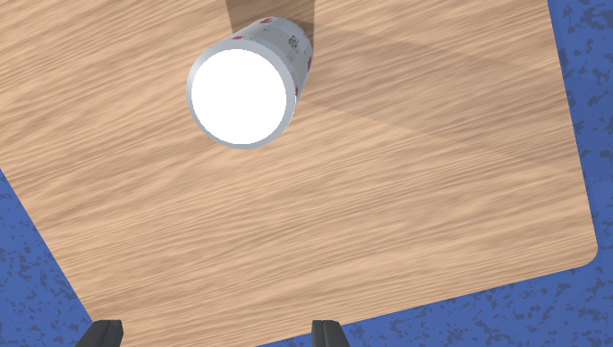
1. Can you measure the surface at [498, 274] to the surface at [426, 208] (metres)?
0.081 metres.
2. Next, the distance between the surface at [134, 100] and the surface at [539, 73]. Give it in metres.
0.287 metres.
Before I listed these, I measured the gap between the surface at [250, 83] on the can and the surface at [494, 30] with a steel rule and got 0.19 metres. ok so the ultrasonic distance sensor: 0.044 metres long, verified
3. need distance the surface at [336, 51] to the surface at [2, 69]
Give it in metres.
0.246 metres.
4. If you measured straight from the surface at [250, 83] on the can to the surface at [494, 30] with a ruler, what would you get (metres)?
0.19 metres.
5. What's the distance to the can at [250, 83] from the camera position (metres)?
0.239 metres.
